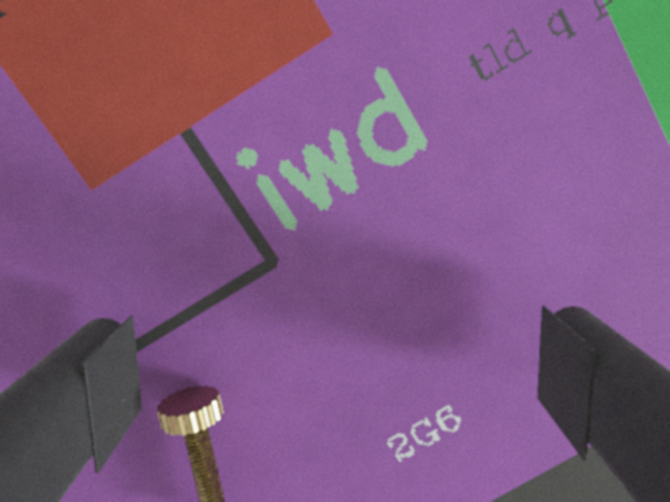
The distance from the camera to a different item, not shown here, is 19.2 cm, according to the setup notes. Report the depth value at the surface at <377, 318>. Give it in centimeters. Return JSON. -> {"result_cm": 14}
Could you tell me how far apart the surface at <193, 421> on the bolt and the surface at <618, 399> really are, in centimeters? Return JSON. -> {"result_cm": 8.5}
